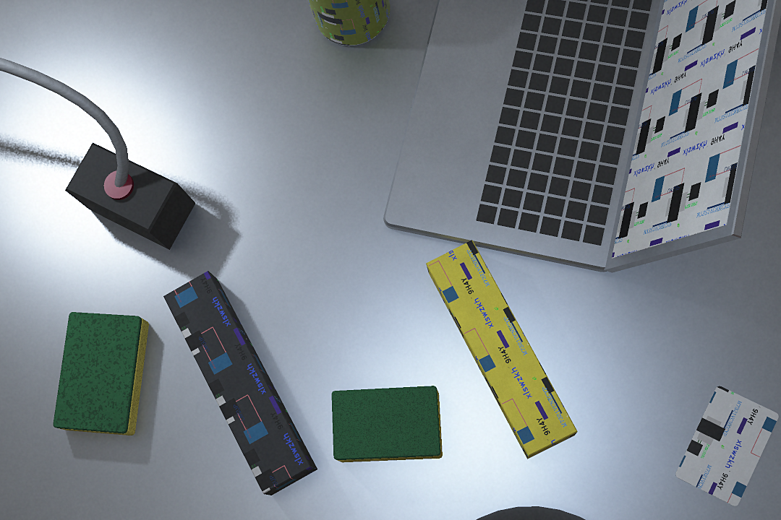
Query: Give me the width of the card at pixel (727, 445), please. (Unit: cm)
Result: about 5.4 centimetres
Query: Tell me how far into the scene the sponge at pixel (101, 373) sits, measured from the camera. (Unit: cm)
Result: about 98.1 centimetres
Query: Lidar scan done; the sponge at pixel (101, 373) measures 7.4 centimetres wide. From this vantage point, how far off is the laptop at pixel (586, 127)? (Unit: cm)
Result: about 98 centimetres
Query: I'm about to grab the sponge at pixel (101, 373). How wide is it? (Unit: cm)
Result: 7.4 centimetres
